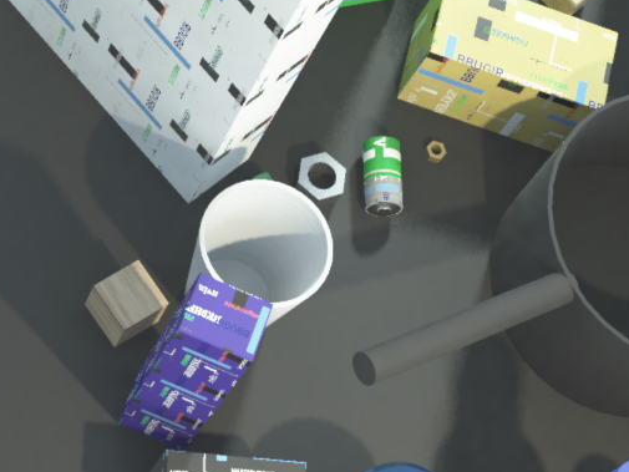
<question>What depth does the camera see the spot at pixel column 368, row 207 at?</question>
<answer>136.2 cm</answer>
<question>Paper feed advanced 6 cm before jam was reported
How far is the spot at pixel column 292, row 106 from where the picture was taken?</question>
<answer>139.2 cm</answer>
